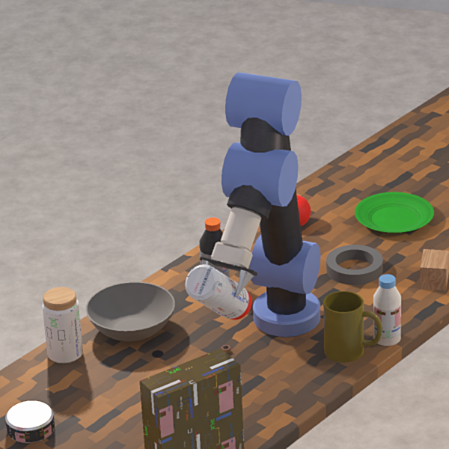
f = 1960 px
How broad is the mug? 11 centimeters
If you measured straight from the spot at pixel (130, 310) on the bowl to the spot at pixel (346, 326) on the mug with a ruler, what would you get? 45 centimeters
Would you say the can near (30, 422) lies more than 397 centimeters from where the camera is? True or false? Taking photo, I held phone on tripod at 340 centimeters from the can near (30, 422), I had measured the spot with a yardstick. false
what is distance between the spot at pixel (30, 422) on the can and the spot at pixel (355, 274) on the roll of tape 75 centimeters
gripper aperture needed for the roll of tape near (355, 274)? 11 centimeters
